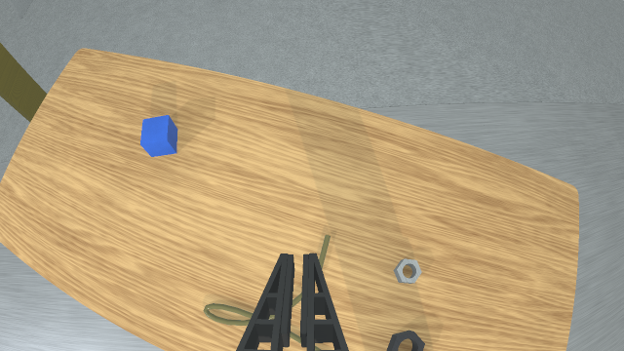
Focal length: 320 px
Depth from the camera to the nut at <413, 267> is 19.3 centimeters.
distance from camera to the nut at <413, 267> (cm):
19.3
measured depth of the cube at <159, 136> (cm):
20.3
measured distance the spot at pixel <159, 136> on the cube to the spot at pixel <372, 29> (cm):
119.9
